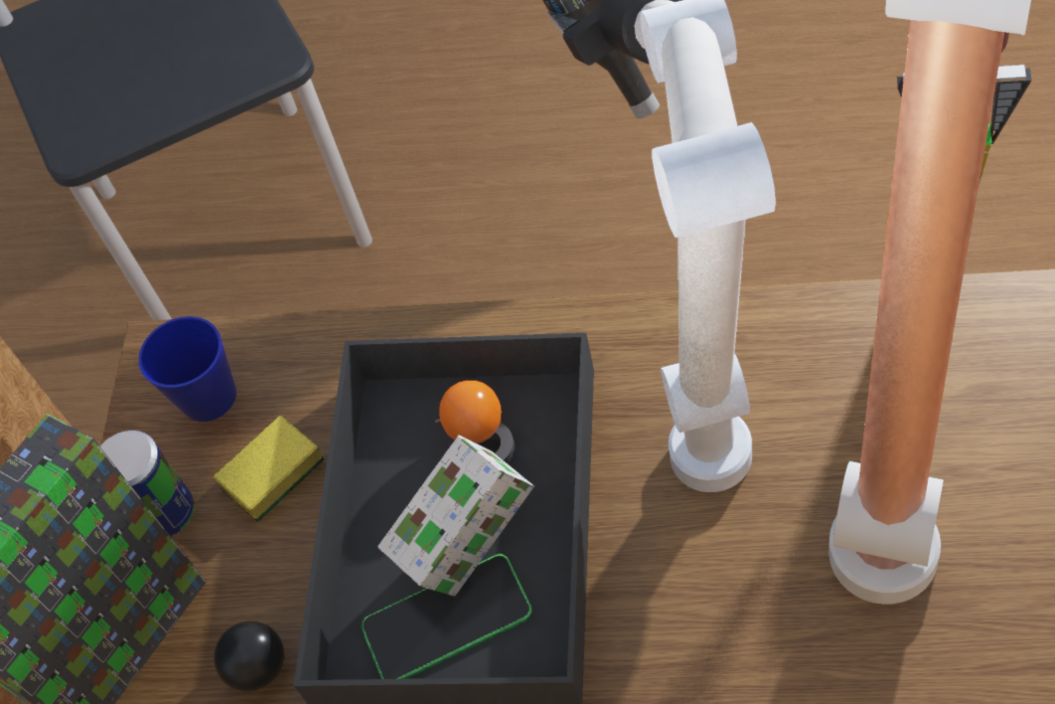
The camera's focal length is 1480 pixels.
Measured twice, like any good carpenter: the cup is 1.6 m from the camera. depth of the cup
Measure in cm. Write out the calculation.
Depth = 160.0 cm (from the question)
No estimate is needed, so the answer is 160.0 cm.
